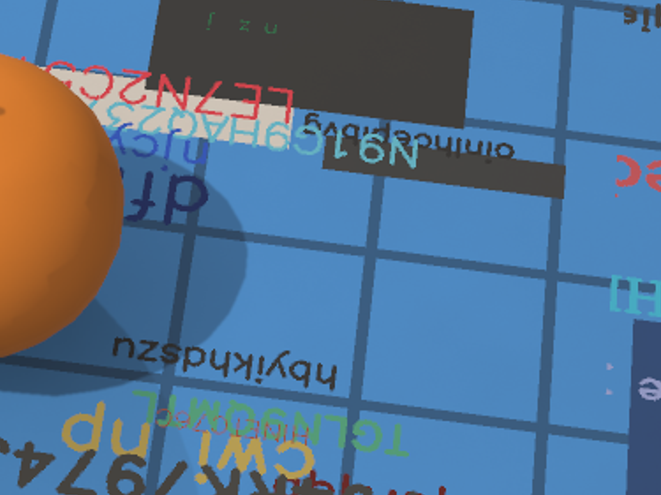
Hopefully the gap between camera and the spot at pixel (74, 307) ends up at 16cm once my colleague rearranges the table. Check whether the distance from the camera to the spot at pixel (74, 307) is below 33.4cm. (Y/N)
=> N
